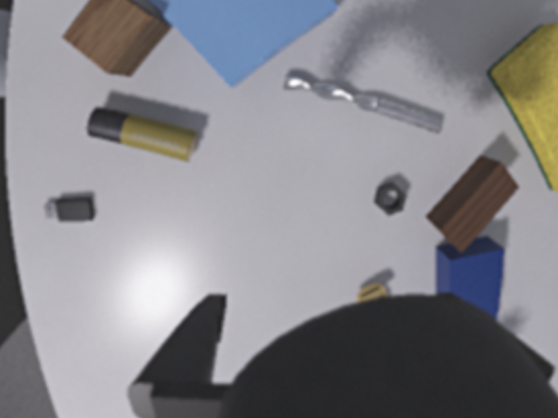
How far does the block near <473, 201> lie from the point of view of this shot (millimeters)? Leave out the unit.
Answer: 216
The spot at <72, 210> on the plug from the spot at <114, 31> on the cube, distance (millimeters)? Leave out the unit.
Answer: 130
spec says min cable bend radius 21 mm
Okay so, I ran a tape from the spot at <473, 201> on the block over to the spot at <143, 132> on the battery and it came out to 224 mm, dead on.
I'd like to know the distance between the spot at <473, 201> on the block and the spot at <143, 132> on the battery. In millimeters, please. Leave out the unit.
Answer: 224
